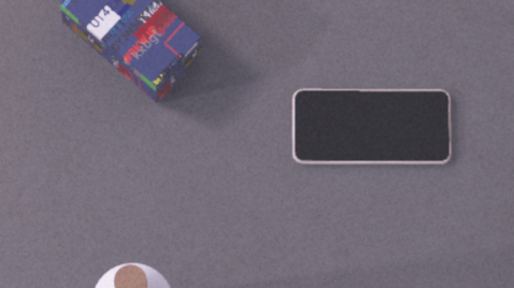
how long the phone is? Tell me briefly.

Around 0.16 m long.

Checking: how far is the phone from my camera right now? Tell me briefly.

Roughly 2.97 m.

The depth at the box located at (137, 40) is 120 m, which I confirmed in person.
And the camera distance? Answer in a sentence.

About 2.93 m, going by the photo. Is 120 m a typo?

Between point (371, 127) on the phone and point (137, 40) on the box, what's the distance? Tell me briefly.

Around 0.25 m.

